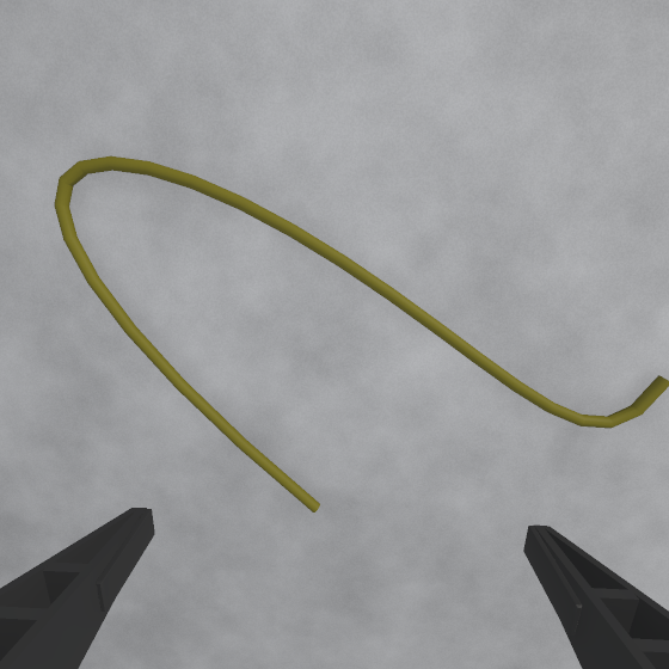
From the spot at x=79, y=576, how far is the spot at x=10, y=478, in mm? 203
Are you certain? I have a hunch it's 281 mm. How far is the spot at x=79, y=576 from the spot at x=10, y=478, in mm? 203
